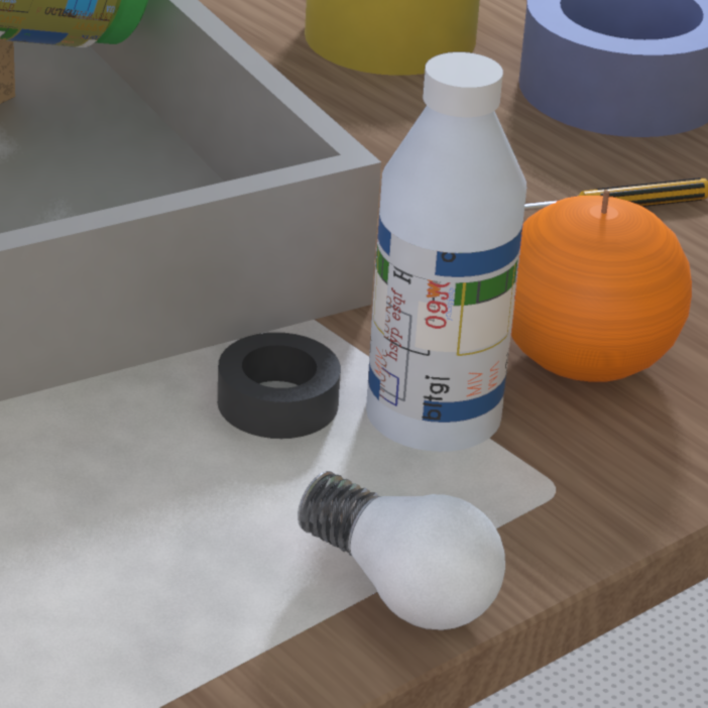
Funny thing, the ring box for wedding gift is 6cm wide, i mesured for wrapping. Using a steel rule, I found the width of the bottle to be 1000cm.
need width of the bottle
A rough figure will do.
About 6cm, going by the photo. Is 1000cm a typo?
